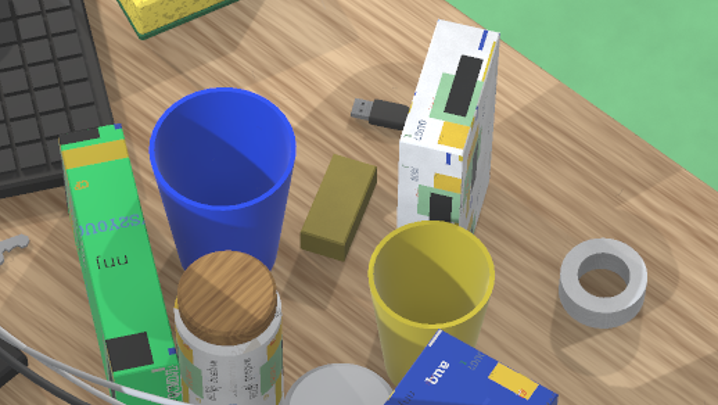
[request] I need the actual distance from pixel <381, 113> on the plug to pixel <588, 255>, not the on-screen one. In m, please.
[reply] About 0.17 m.
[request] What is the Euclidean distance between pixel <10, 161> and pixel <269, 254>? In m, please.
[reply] About 0.18 m.
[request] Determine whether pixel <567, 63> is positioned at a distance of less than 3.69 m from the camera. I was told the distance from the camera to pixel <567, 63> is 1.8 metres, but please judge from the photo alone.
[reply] Yes.
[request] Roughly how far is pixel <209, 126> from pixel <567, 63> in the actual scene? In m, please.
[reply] About 0.94 m.
